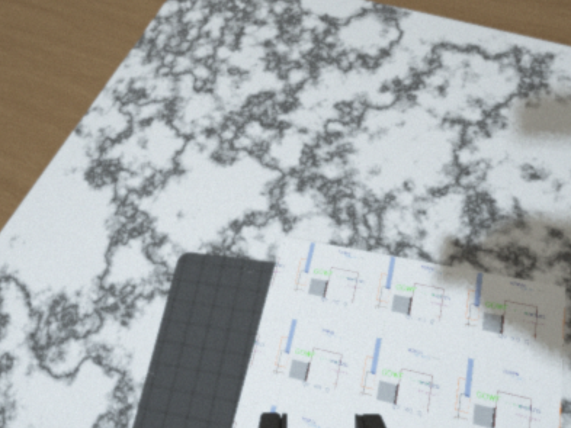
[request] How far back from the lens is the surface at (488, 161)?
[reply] 44.2 centimetres.
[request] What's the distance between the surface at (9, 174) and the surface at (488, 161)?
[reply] 138.5 centimetres.
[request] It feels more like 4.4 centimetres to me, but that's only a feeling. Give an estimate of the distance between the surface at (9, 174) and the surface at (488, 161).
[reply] 138.5 centimetres.
